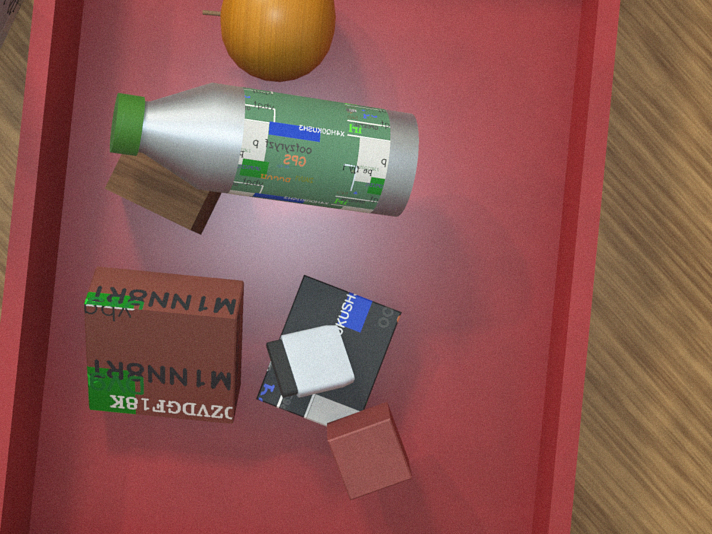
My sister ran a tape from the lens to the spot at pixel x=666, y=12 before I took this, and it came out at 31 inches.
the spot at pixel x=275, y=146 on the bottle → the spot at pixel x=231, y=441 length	6.7 inches
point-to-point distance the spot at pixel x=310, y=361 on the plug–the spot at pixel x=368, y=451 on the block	2 inches
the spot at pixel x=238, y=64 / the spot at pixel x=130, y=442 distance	7.8 inches
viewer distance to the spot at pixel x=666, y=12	31 inches
